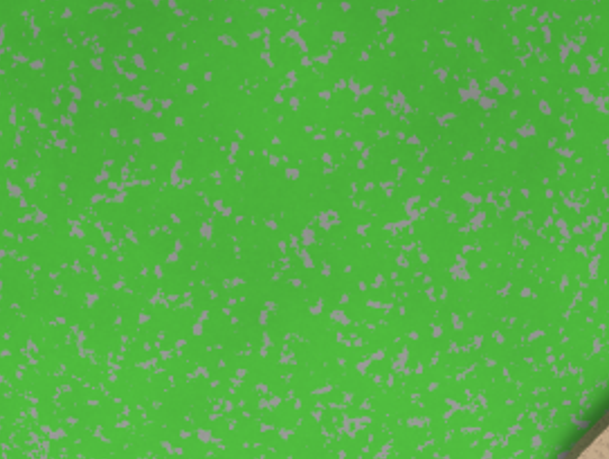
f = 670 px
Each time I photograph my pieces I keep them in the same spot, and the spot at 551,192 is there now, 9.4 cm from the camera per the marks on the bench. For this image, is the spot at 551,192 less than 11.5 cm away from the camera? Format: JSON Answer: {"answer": true}
